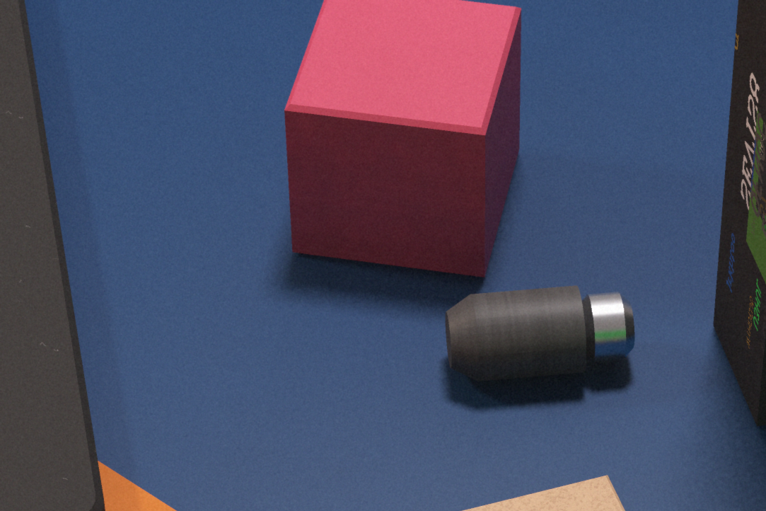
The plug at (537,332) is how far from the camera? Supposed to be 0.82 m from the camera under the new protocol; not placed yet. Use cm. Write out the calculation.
Physical span ≈ 5.1 cm
Edge pixels: (446, 340), (633, 324)
Span in the image = √((633 − 446)² + (340 − 324)²) = 188 px
Focal length ≈ 3020 px
Distance = focal length × physical span ÷ span in the image = 3020 × 5.1 ÷ 188 = 81.9 cm
